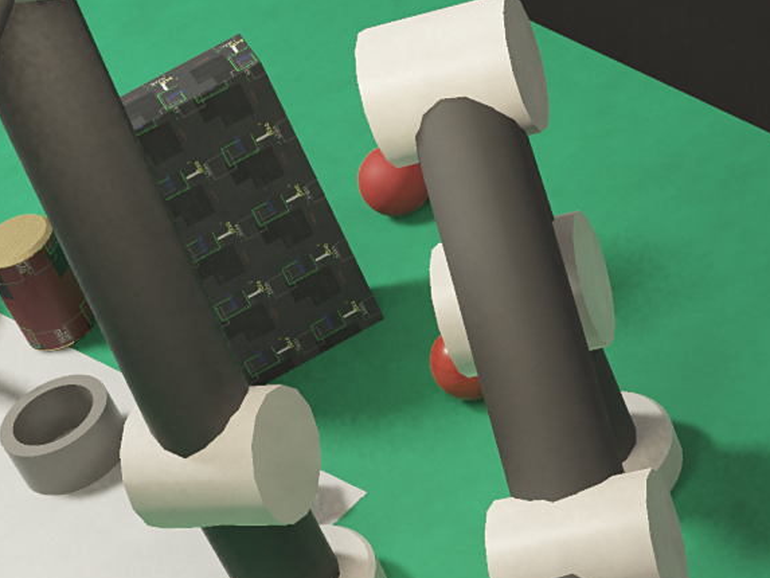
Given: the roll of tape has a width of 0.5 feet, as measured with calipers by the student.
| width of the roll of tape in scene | 0.5 feet. |
